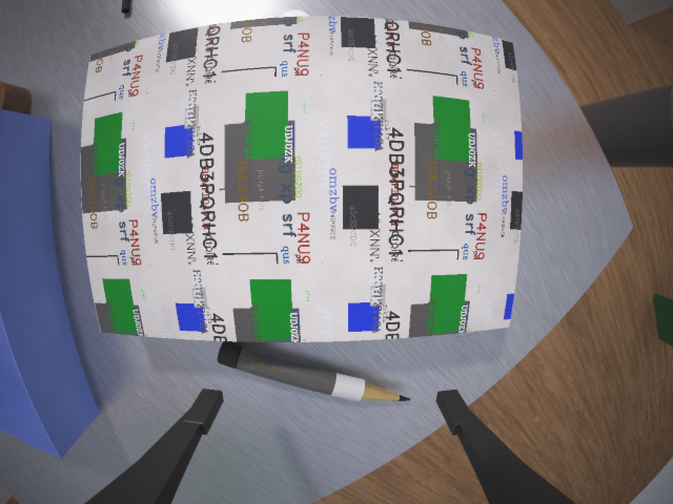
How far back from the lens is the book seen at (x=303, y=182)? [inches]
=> Around 5.6 inches.
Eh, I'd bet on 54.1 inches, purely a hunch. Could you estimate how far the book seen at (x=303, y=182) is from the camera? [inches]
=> Looks like 5.6 inches.
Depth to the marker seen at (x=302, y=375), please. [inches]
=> Somewhere near 7.2 inches.
